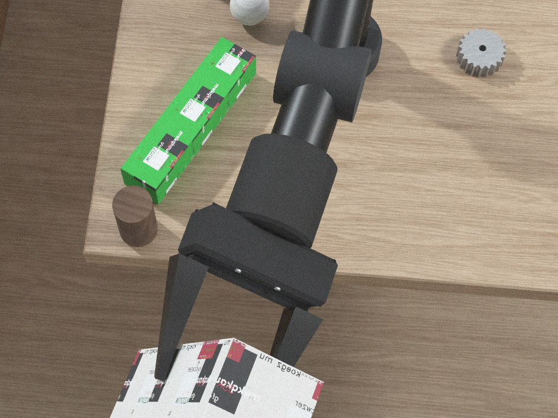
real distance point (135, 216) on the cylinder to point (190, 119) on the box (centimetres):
13
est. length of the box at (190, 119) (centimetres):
18.6
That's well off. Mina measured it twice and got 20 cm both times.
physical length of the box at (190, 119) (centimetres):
20
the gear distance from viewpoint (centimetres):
129.1
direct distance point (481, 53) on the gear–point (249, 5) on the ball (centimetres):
26.9
